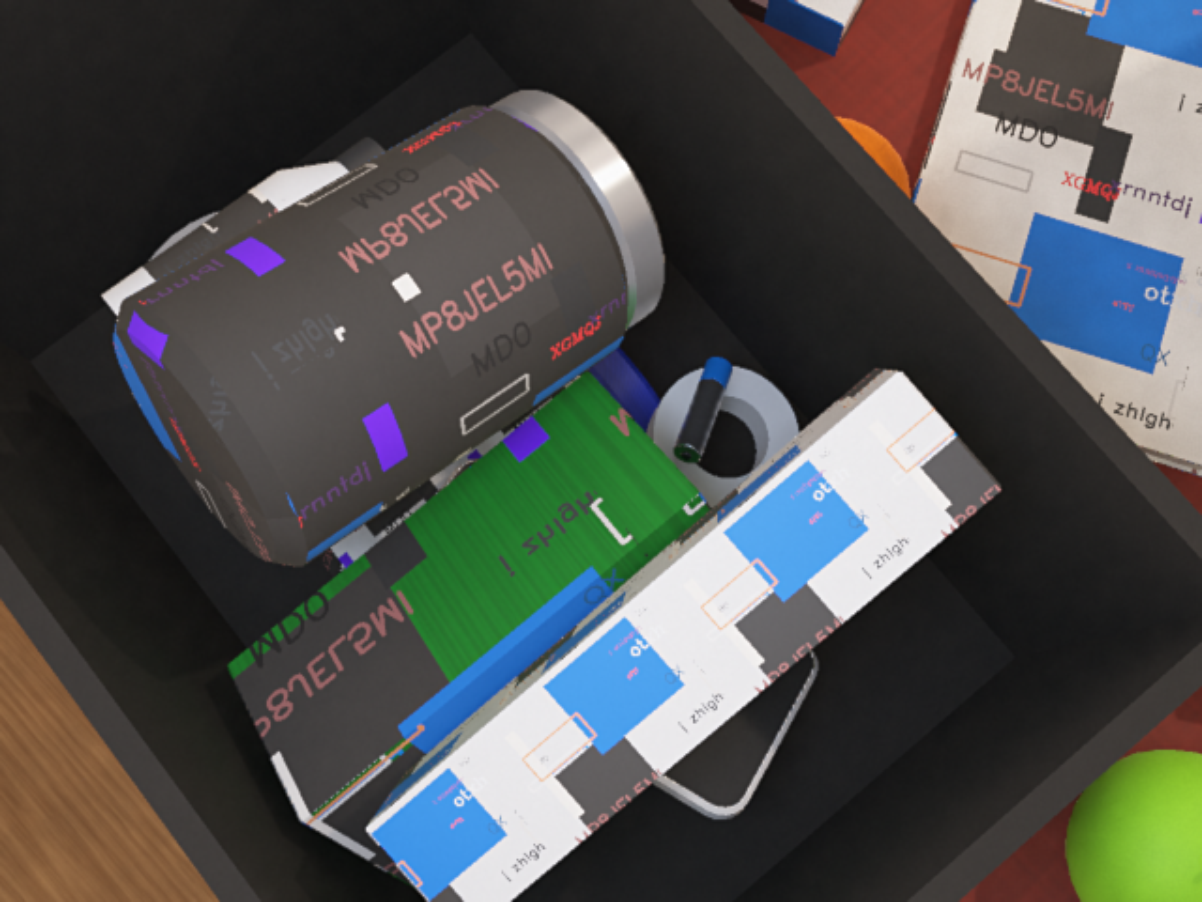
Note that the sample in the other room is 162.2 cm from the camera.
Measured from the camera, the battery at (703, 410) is 50.8 cm away.
